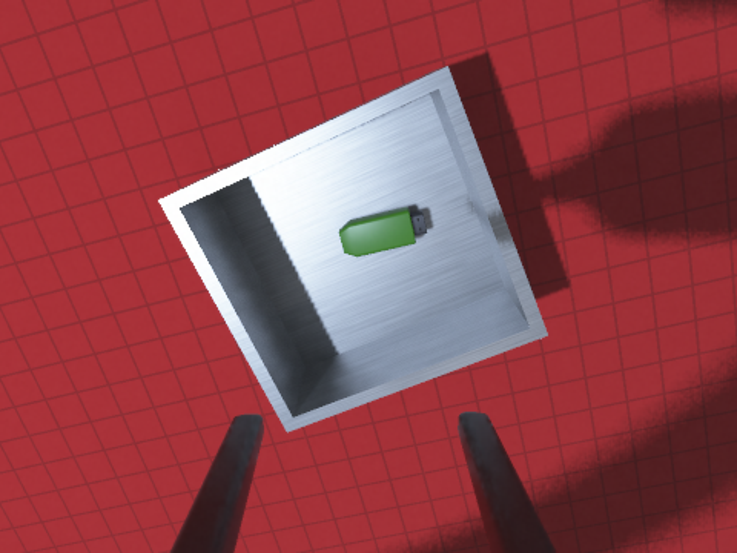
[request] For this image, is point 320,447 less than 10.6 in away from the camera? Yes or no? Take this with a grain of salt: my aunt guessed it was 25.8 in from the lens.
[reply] no
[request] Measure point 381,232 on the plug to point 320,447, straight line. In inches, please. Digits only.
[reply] 5.6
